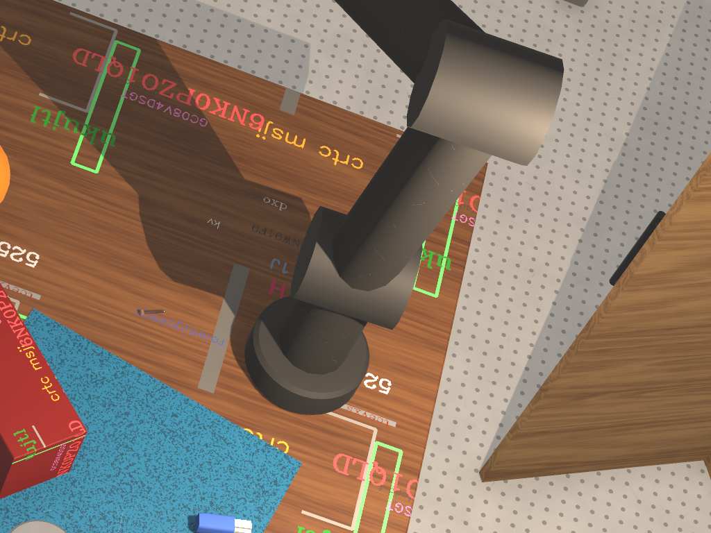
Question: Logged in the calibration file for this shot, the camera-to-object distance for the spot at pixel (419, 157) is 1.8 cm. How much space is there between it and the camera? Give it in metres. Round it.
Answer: About 1.8 m, going by the photo. Is 1.8 cm a typo?

